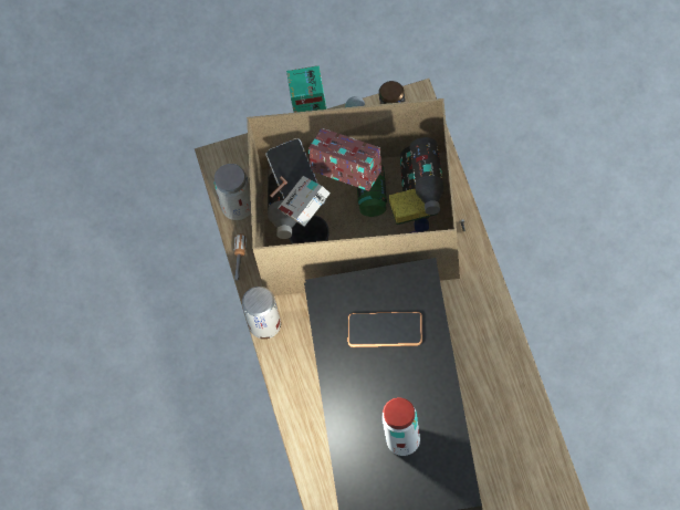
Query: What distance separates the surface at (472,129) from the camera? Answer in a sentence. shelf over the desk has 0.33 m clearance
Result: The distance between the lens and the surface at (472,129) is 5.28 m.
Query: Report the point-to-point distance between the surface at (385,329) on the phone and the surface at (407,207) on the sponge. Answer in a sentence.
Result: The 3D distance between the surface at (385,329) on the phone and the surface at (407,207) on the sponge comes to 0.29 m.
